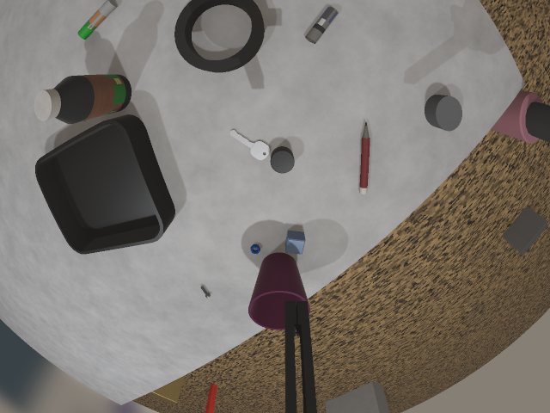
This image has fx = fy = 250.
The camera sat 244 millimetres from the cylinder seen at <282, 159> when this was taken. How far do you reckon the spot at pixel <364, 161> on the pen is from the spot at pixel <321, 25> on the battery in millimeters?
Approximately 145 millimetres

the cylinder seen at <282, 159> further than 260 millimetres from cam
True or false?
False

